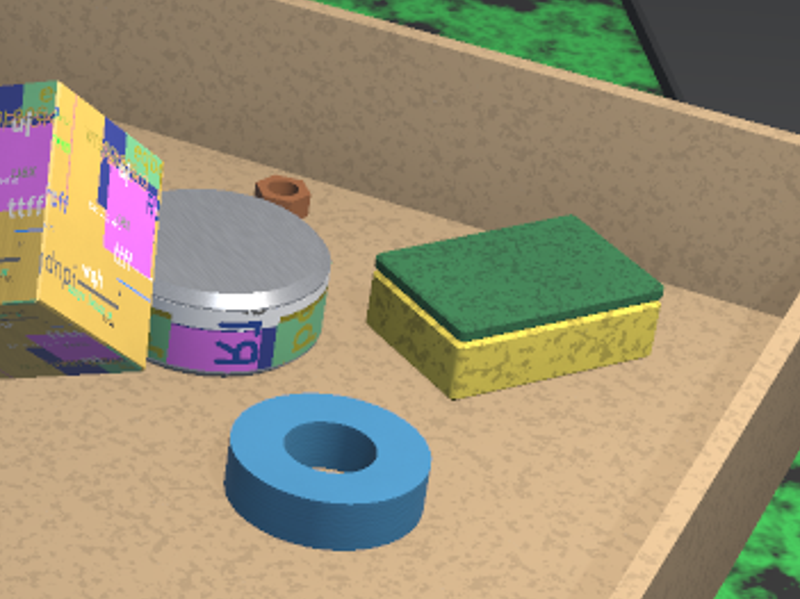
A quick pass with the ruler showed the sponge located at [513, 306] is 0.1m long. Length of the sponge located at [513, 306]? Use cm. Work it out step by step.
True size = 10.0 cm (as stated)
No estimate is needed, so the answer is 10.0 cm.
